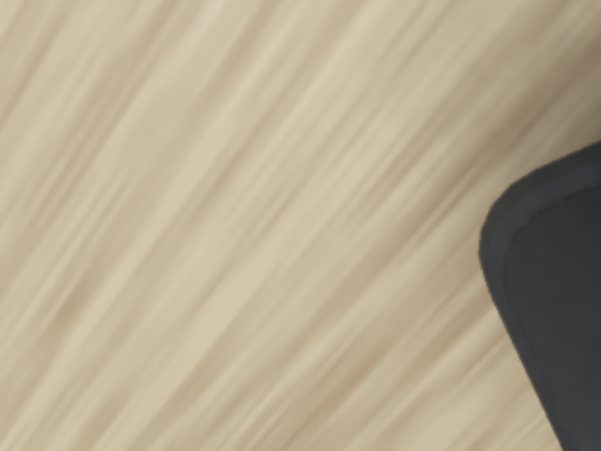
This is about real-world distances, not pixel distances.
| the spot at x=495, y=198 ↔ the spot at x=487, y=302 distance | 14 millimeters |
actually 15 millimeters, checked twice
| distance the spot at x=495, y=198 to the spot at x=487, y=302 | 15 millimeters |
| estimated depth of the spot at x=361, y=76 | 88 millimeters |
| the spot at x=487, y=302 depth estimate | 99 millimeters |
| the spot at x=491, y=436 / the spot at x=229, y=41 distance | 66 millimeters |
